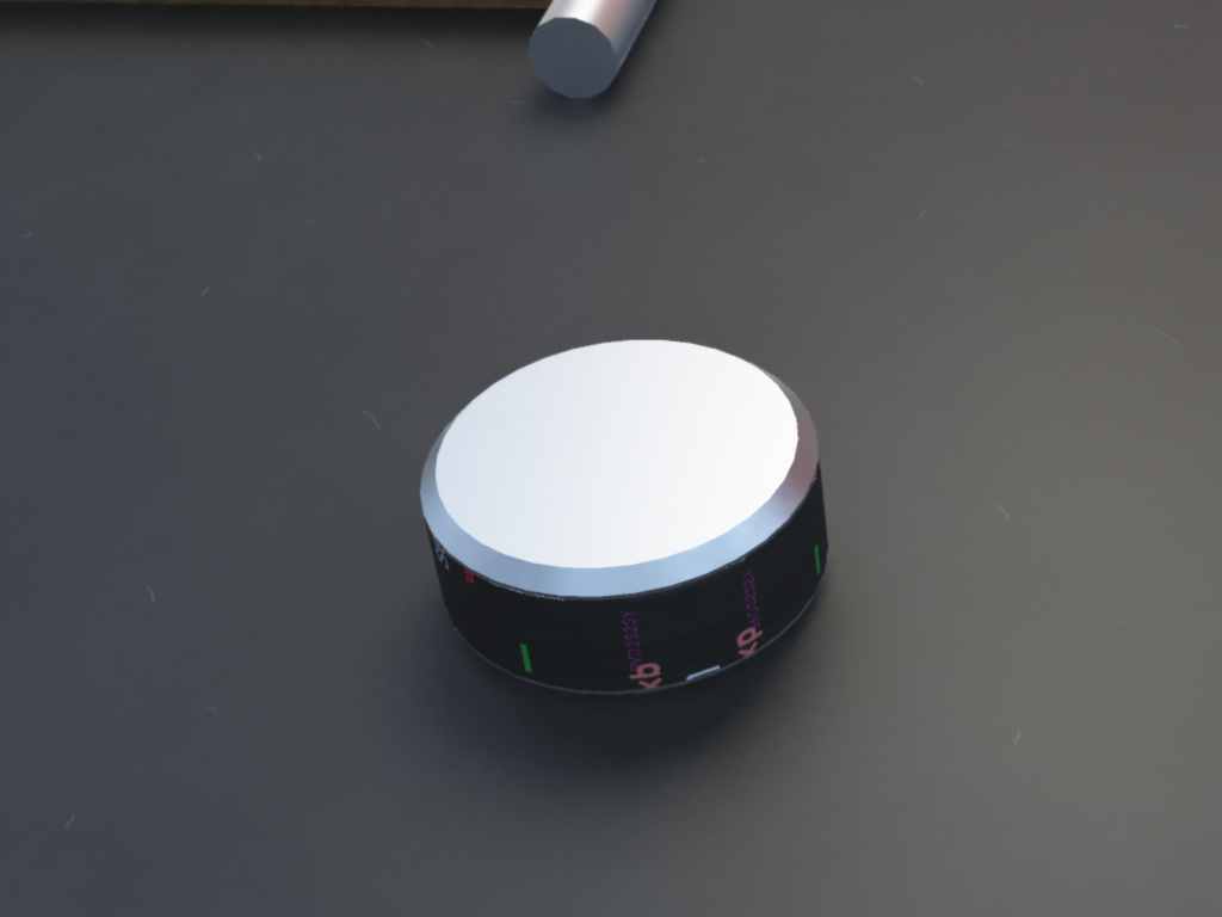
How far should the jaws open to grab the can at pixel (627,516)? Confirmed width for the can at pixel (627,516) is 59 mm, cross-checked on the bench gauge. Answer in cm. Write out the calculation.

Actual size ≈ 5.9 cm (as stated)
Answer: 5.9 cm
